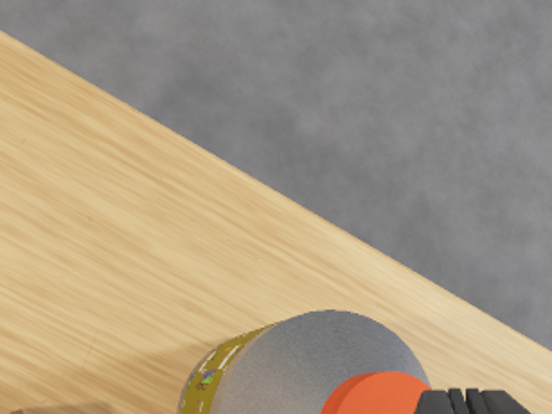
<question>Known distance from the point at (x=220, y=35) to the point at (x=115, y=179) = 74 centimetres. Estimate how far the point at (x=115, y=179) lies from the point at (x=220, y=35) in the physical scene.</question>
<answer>74 centimetres</answer>
